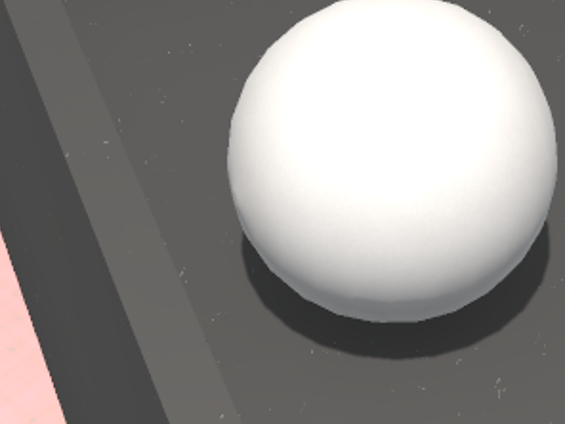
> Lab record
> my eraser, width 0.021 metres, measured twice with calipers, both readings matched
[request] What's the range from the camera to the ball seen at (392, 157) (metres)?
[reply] 0.342 metres
